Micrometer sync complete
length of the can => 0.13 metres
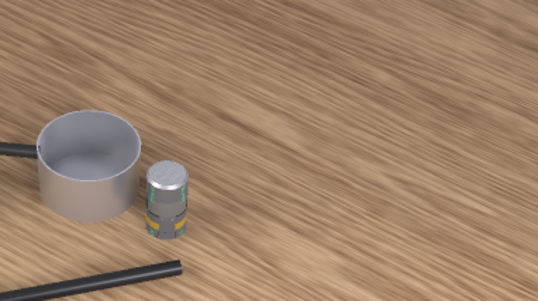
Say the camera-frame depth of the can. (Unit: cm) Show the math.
True size ≈ 13.0 cm (your figure)
Edge pixels: (165, 239), (168, 161)
Size in the image = √((168 - 165)² + (239 - 161)²) = 78 px
Focal length ≈ 1710 px
Distance from the camera = focal length × true size / size in the image = 1710 × 13.0 / 78 = 285.0 cm
